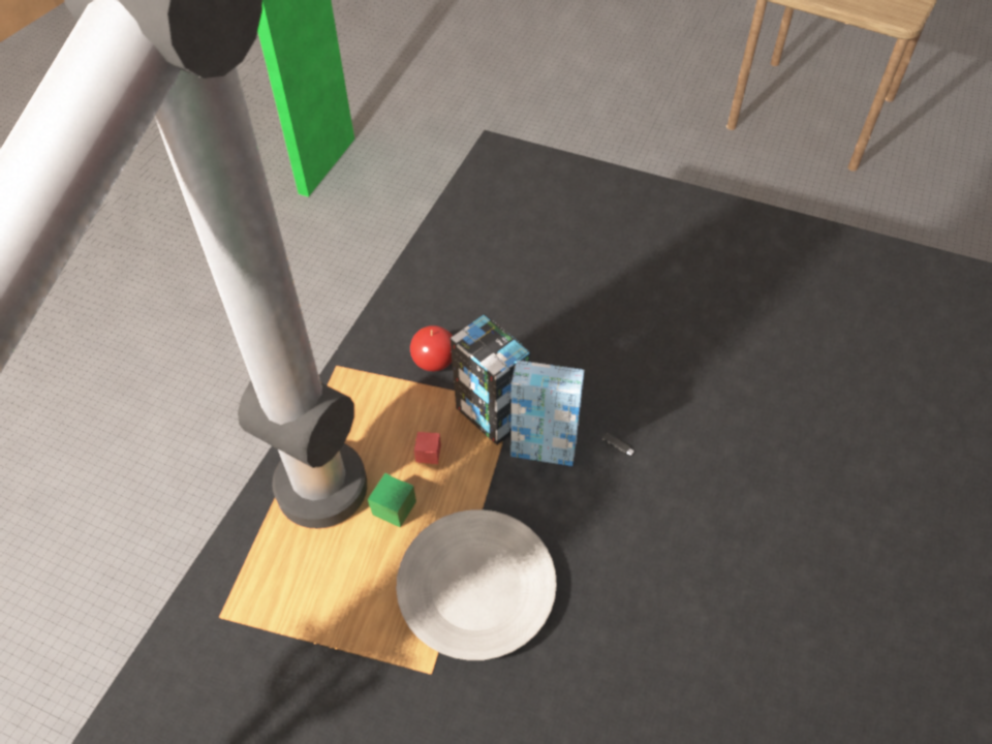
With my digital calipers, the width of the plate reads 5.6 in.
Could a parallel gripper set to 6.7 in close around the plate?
Yes.
